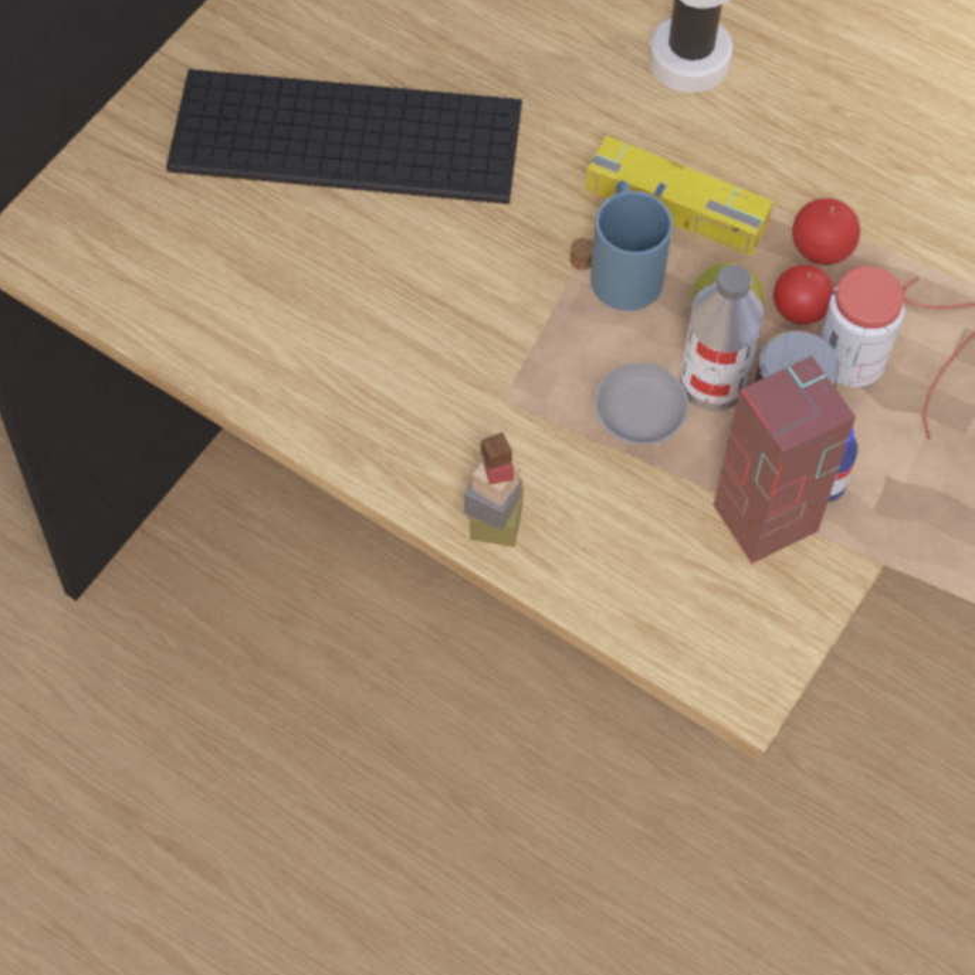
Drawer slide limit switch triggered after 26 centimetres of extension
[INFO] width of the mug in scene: 7 centimetres
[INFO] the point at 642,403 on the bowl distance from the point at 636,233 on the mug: 18 centimetres
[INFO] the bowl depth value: 207 centimetres
